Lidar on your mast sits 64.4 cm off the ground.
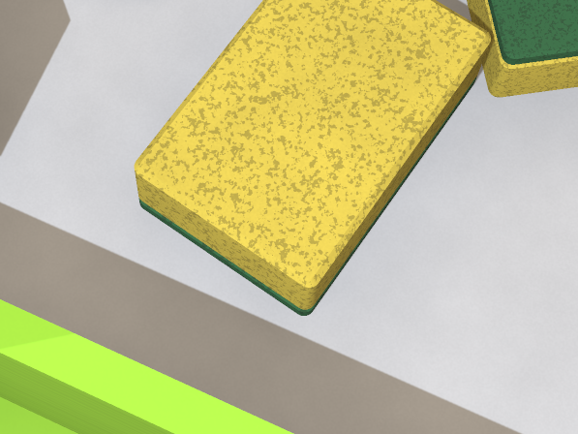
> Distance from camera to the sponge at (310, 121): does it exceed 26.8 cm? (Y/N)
Y
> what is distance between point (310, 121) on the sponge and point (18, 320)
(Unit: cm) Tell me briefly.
Estimated: 11.4 cm.
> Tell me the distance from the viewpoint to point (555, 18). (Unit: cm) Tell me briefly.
44.3 cm, roughly.
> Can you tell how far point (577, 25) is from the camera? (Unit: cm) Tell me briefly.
About 44.2 cm.
